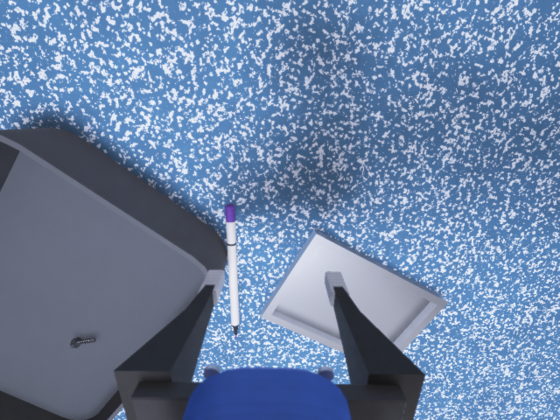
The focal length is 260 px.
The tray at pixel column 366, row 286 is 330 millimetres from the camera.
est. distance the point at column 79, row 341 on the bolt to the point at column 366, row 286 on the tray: 382 millimetres
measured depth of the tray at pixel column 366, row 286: 330 millimetres
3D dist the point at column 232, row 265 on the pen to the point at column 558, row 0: 409 millimetres
